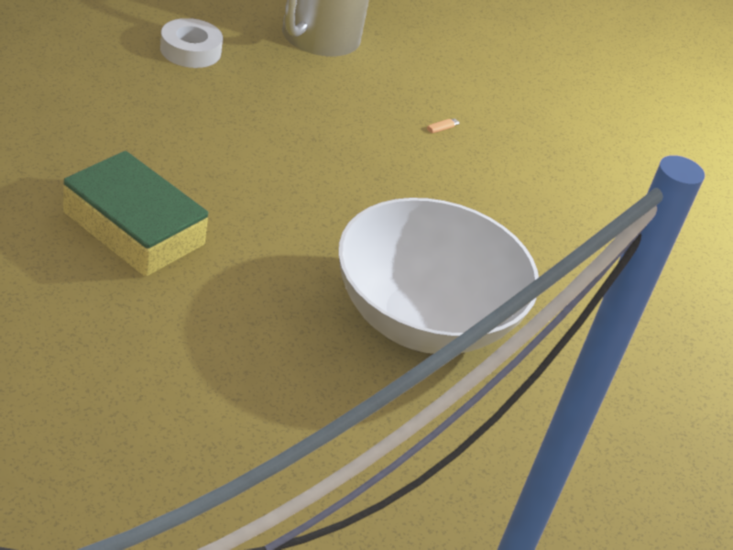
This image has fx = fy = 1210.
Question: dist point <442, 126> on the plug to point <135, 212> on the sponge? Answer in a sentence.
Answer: They're about 35.7 cm apart.

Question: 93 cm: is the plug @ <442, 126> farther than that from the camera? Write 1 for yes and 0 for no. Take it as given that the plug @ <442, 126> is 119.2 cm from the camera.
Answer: 1

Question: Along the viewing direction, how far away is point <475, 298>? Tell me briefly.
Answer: 100.5 cm from the camera.

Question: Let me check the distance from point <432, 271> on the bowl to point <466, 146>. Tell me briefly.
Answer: 20.9 cm

